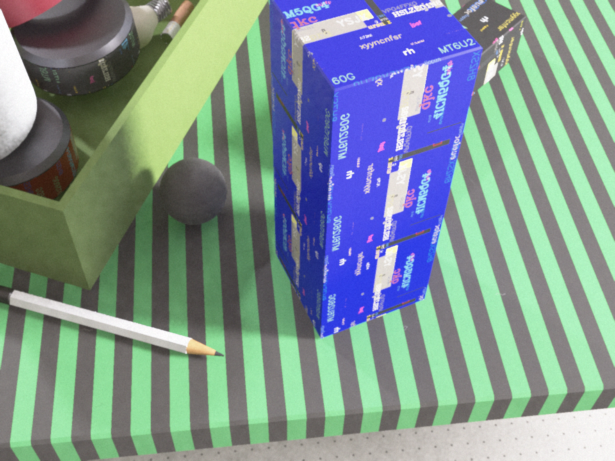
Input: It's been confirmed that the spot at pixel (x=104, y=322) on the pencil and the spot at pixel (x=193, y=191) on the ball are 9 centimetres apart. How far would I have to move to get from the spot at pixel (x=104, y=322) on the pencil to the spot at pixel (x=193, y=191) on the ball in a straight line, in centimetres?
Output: 9
